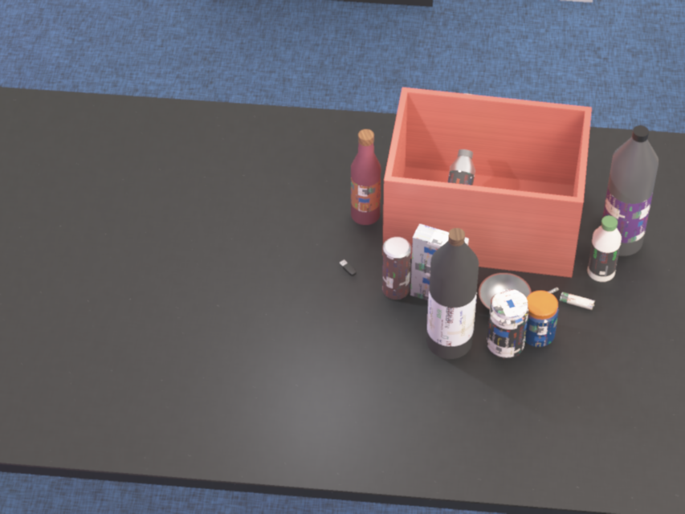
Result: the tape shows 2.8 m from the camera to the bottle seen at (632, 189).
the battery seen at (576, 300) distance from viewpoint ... 2.85 m
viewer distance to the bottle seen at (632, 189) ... 2.8 m
